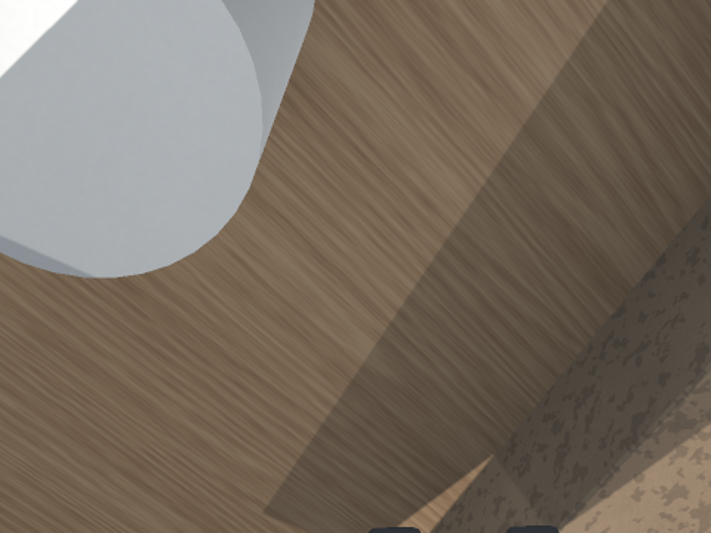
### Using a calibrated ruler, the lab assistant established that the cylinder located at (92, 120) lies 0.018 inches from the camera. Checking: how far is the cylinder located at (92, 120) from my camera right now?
I think there's been a mix-up: it looks like 3.1 inches, not 0.018 inches.

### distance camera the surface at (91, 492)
8.7 inches.

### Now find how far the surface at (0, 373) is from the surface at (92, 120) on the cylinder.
5.7 inches.

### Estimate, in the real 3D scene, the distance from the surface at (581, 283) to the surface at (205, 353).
3.8 inches.

